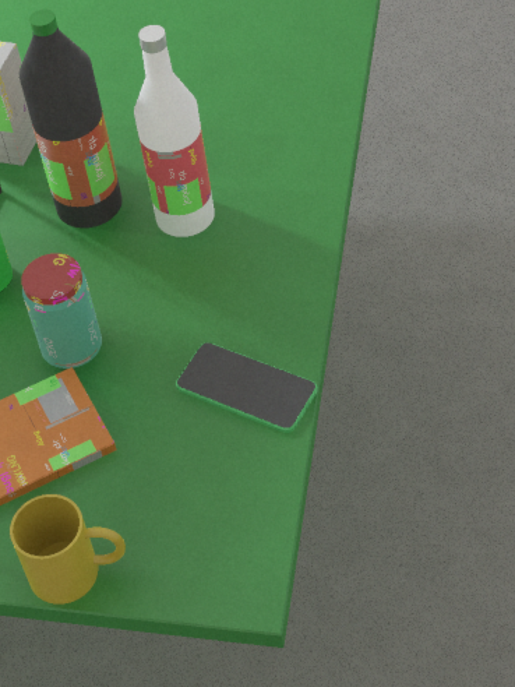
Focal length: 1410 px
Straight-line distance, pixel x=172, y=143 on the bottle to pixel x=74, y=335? 0.26 m
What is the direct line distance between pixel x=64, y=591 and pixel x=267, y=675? 0.74 m
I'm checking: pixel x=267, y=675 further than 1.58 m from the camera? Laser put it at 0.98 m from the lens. nope
